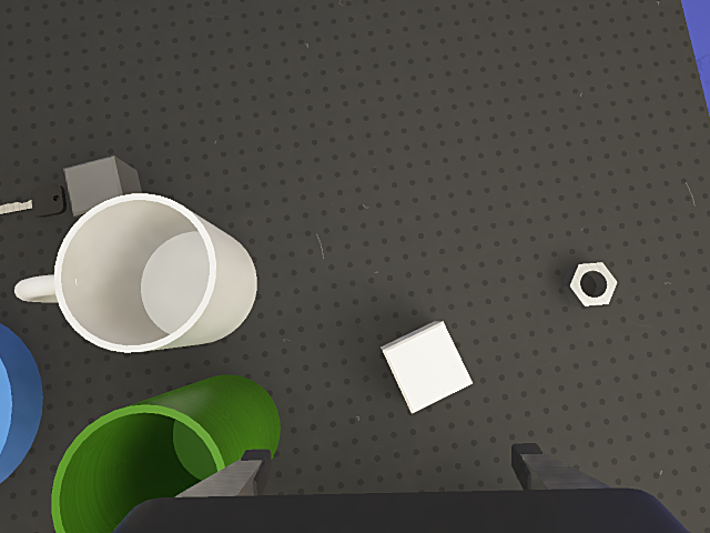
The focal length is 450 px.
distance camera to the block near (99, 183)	10.6 inches.
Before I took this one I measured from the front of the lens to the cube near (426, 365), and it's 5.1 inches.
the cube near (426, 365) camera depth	5.1 inches.
